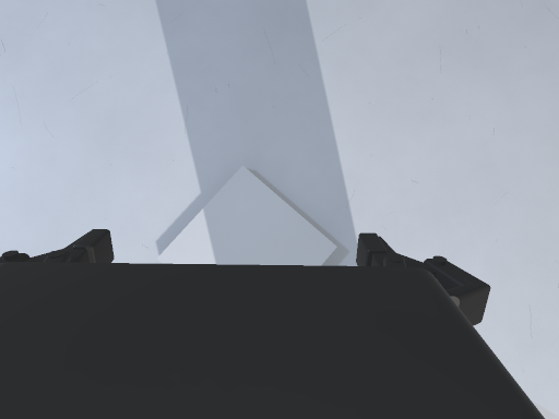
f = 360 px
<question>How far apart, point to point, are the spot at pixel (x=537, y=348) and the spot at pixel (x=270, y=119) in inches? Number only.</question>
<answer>8.6</answer>
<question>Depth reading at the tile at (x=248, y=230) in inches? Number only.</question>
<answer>9</answer>
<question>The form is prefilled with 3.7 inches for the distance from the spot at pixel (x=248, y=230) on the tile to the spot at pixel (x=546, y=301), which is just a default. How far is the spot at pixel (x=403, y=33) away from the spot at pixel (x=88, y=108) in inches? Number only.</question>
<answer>8.8</answer>
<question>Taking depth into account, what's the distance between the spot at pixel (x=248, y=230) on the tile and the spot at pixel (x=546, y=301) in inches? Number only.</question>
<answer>7.4</answer>
